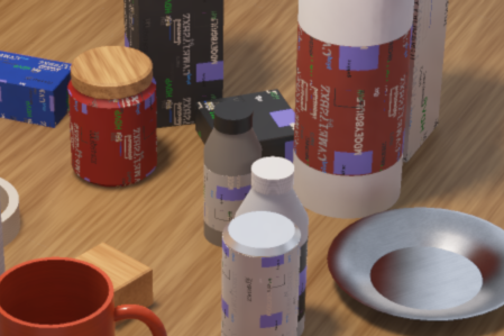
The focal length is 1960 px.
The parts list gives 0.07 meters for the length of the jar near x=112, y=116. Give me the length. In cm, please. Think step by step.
True size = 7.0 cm (as stated)
No estimate is needed, so the answer is 7.0 cm.
